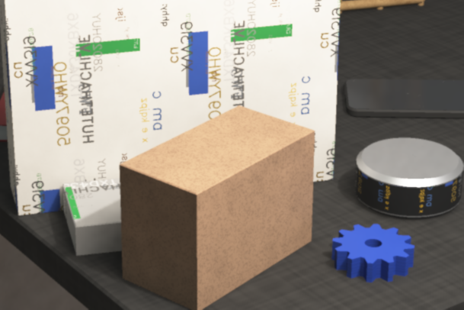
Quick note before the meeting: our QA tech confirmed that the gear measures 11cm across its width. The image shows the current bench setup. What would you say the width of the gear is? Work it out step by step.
True size = 11.0 cm (from the question)
There's nothing to calculate: the width is 11.0 cm.
